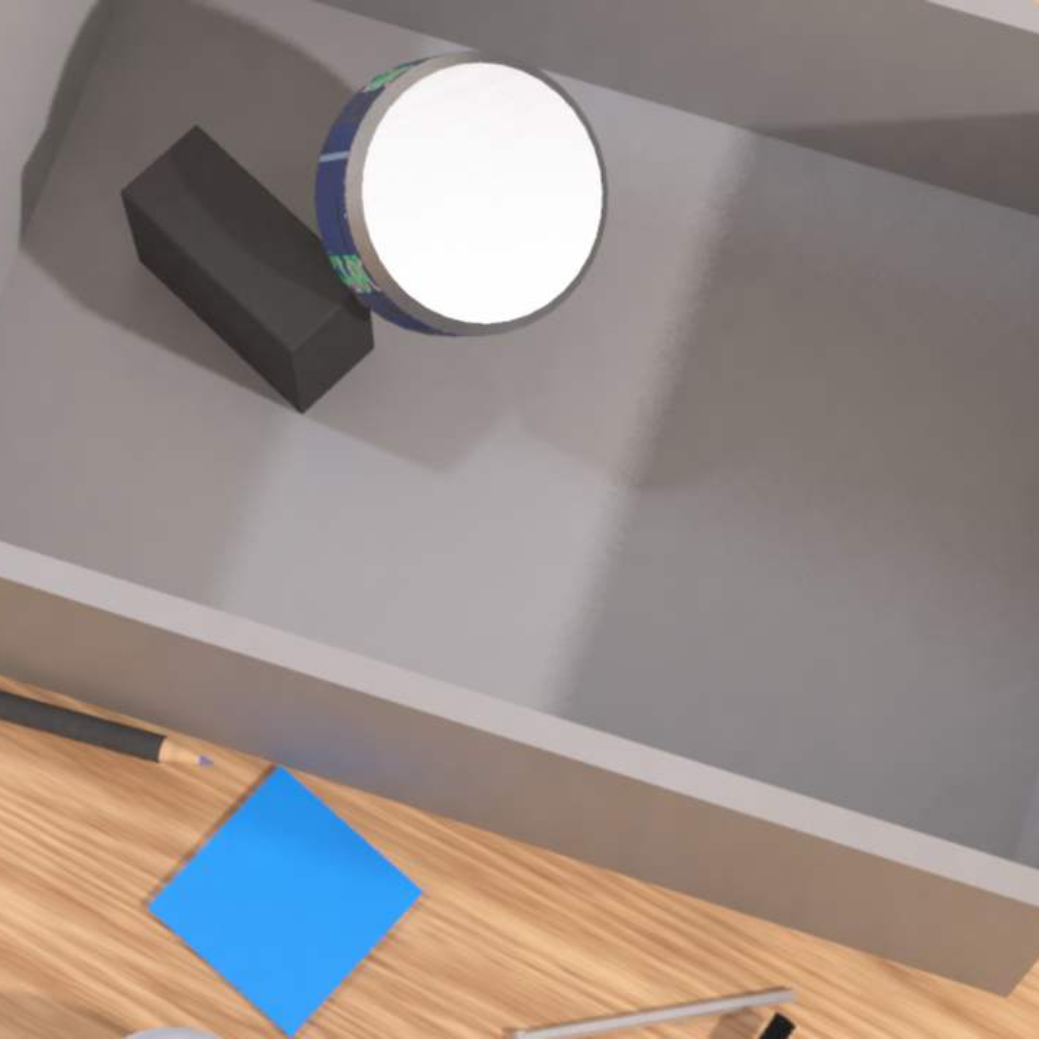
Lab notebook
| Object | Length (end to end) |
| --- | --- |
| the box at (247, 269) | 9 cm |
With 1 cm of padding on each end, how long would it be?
11 cm
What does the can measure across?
8.8 cm
